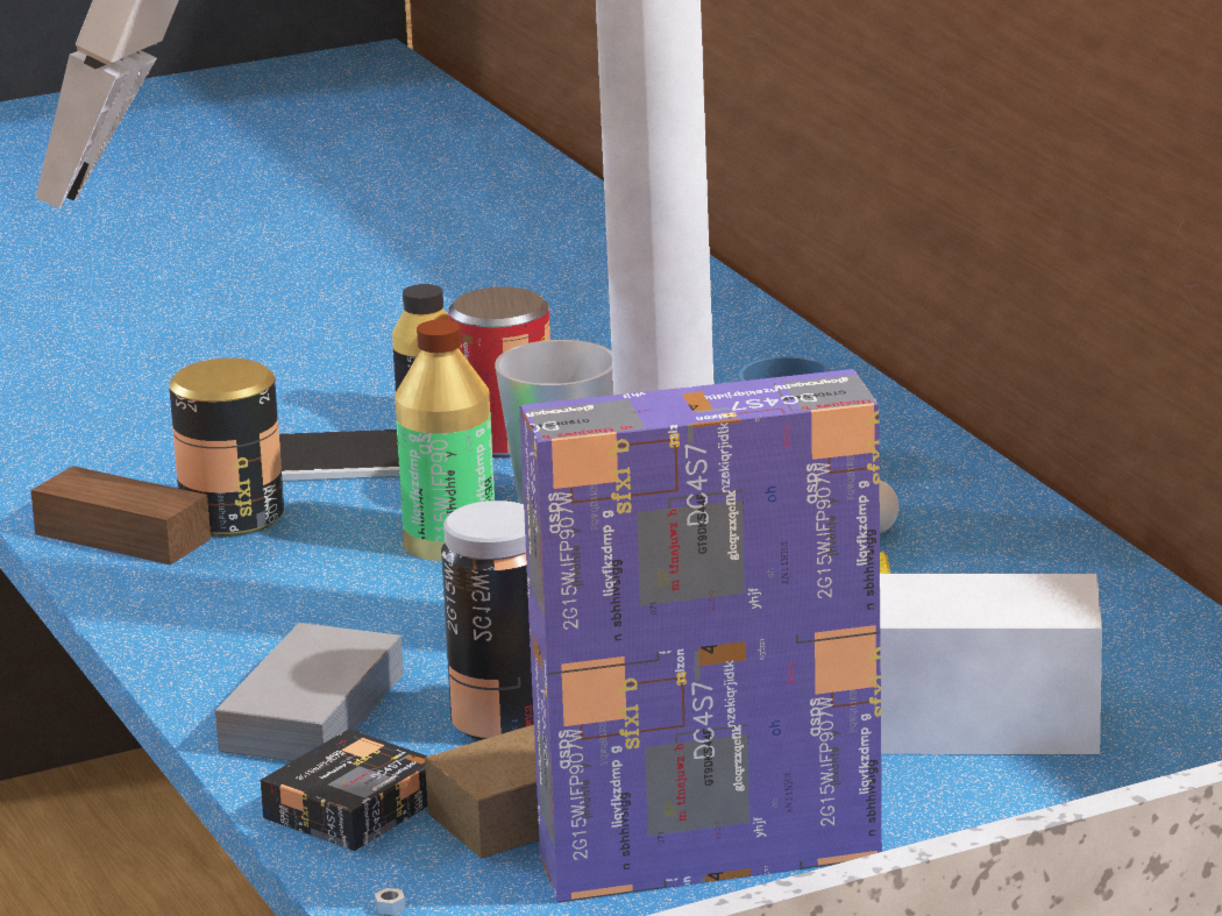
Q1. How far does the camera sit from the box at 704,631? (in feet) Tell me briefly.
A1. Around 7.3ft.

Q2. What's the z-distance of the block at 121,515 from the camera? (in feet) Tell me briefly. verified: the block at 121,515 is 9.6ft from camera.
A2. 9.6ft from the camera.

